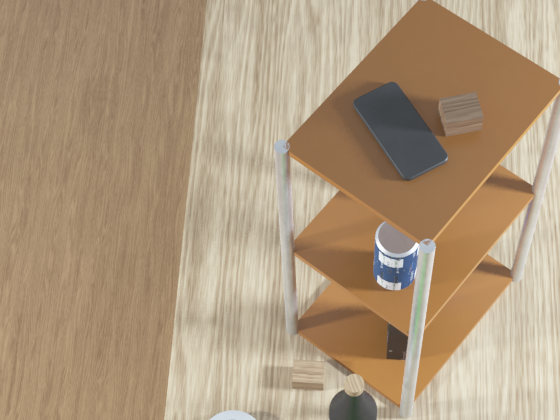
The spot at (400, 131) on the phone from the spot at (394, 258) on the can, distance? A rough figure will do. 0.2 m
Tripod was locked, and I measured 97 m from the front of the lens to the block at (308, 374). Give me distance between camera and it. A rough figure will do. About 2.4 m, going by the photo. Is 97 m a typo?
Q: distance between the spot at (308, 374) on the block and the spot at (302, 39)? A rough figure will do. 0.7 m
